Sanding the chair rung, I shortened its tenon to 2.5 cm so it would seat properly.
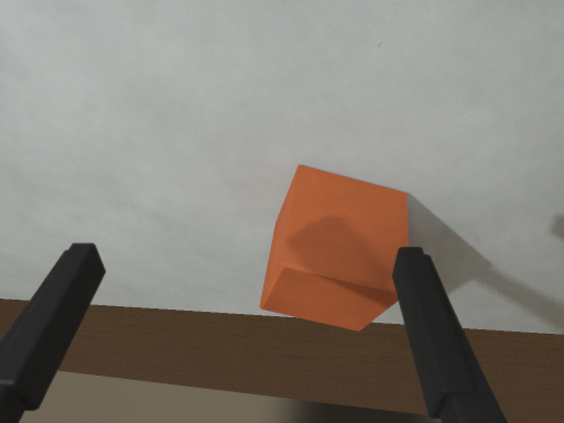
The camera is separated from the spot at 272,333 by 263.1 cm.
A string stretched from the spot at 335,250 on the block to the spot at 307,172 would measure 4 cm.
